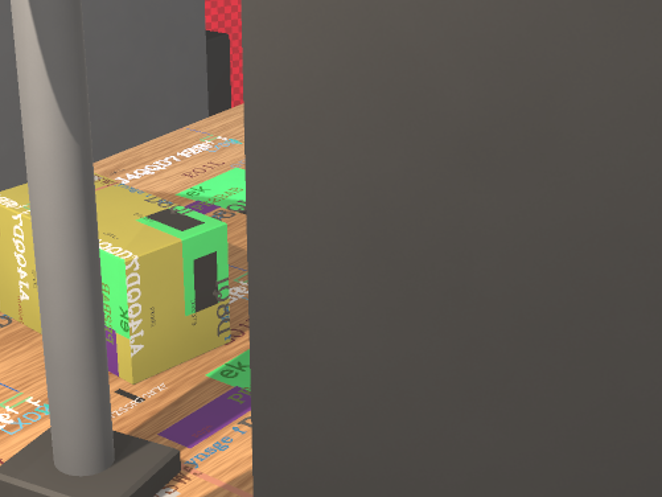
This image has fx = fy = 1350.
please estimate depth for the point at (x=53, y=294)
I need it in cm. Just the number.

57

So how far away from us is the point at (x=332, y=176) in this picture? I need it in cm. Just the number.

33

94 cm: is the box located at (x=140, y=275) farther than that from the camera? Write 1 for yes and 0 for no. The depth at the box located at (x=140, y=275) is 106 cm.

1

